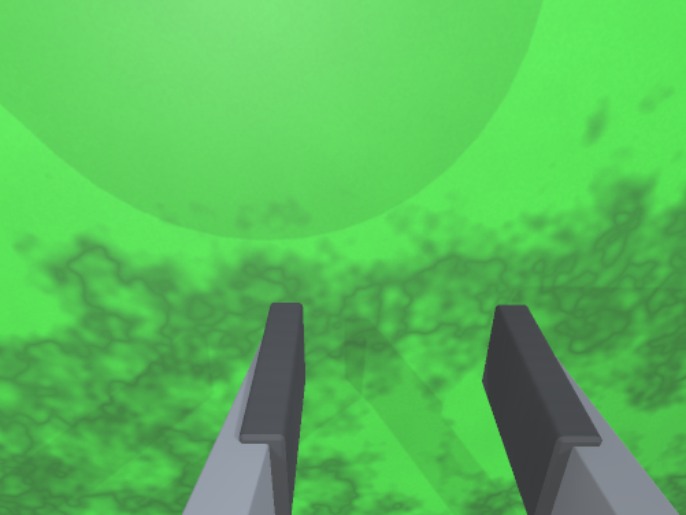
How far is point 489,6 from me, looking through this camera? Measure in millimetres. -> approx. 83 mm
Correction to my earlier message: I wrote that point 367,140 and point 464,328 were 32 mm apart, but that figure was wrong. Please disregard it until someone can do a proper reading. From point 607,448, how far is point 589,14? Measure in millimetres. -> approx. 71 mm
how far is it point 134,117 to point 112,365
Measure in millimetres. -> approx. 61 mm
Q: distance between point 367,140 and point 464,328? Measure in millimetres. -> approx. 53 mm
